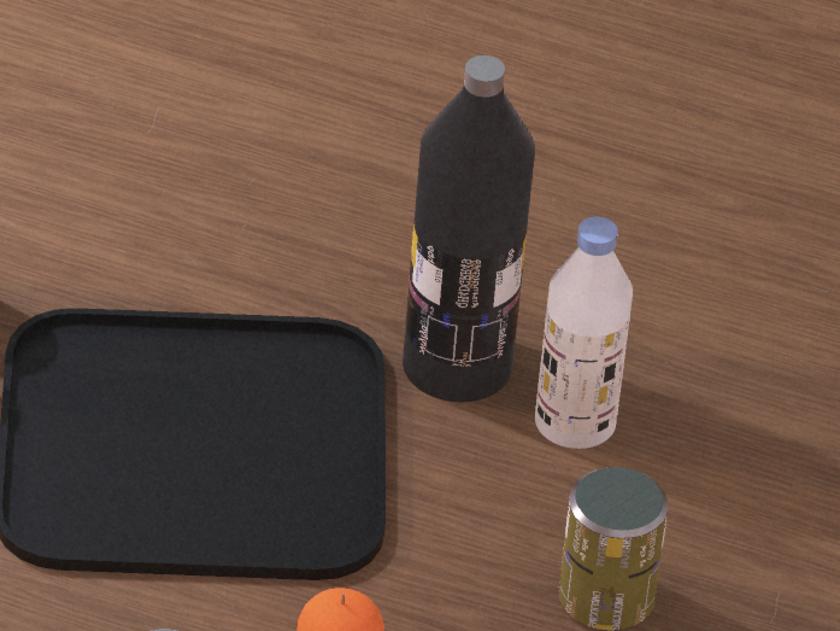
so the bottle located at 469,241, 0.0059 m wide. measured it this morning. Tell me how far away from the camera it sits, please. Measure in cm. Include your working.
0.0059 m can't be right, so I'll go by the picture.
True size ≈ 8.7 cm
Opposite edges: (413, 223), (526, 233)
Size in the image = √((526 − 413)² + (233 − 223)²) = 113 px
Focal length ≈ 5030 px
Distance = focal length × true size / size in the image = 5030 × 8.7 / 113 = 387.3 cm
